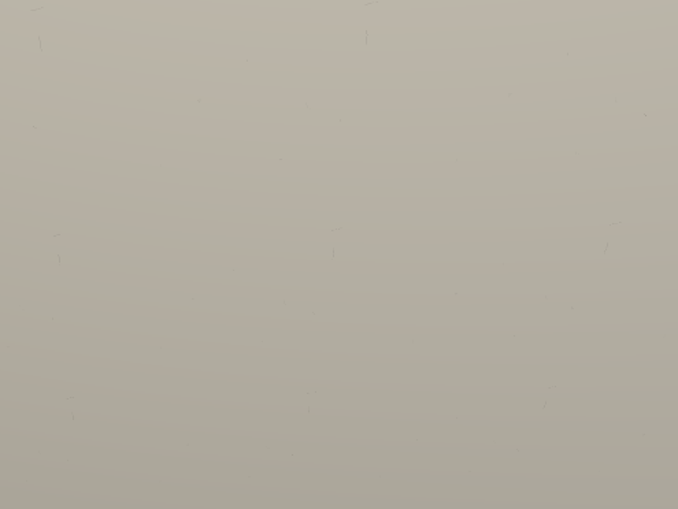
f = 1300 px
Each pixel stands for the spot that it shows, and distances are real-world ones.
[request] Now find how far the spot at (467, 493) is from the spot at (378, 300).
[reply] 0.13m.
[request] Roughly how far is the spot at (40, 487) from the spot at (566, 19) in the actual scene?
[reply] 0.266m.
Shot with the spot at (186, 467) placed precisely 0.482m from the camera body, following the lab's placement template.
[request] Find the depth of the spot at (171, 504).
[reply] 0.501m.
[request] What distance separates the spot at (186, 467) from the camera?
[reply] 0.482m.
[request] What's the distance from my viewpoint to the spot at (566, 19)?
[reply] 0.343m.
